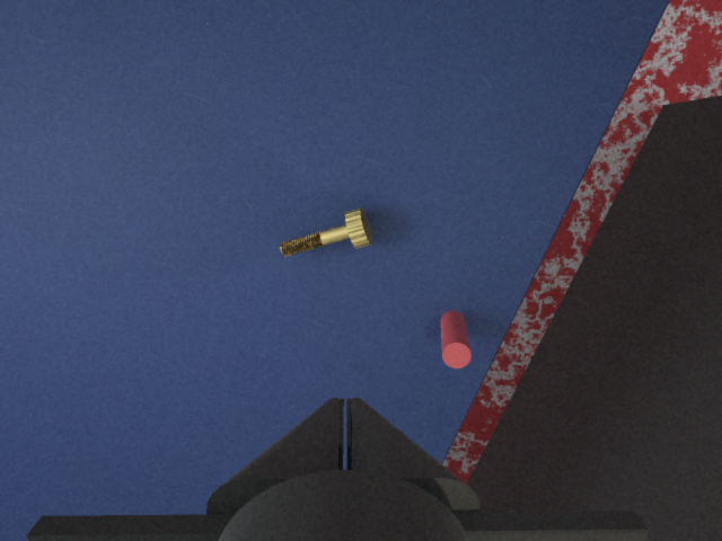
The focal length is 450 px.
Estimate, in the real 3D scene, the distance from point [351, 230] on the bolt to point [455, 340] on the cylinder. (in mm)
141 mm
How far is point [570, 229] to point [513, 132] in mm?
748 mm
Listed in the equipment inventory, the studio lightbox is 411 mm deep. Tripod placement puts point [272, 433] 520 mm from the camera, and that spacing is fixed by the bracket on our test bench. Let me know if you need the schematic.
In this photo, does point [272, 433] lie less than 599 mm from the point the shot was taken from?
Yes
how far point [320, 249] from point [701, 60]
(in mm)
923 mm
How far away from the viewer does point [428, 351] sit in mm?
464 mm
